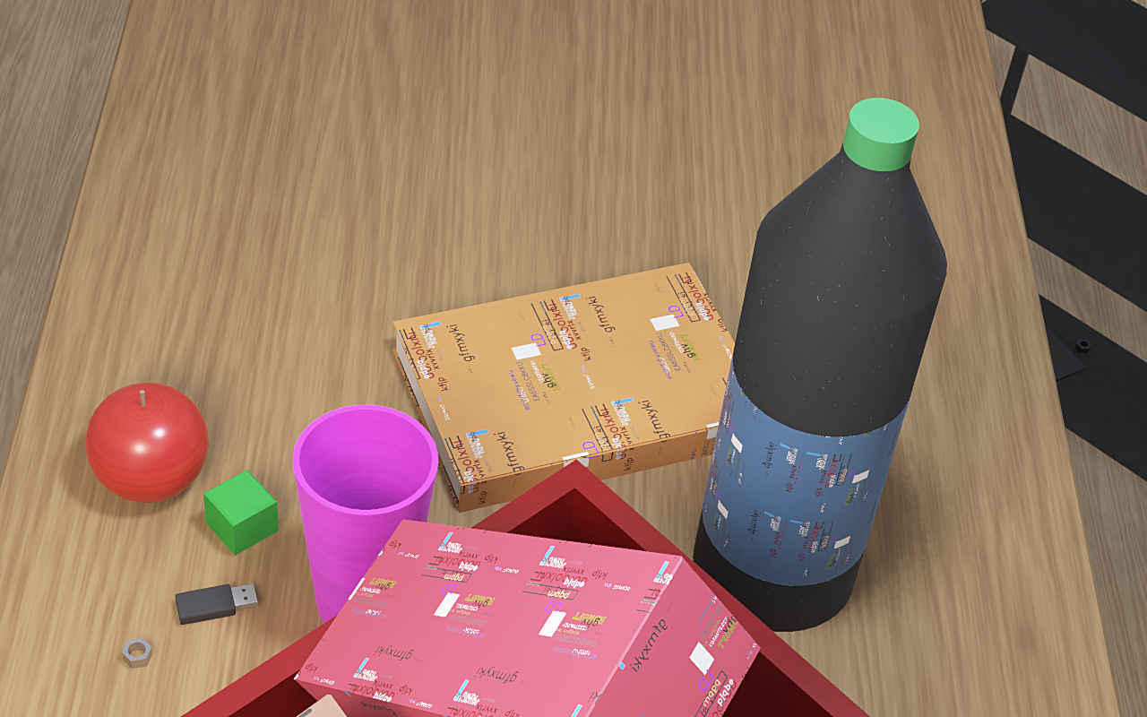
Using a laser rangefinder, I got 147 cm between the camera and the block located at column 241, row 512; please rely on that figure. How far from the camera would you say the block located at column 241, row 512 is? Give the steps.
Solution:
Distance ≈ 147.0 cm (from the question)
No estimate is needed, so the answer is 147.0 cm.
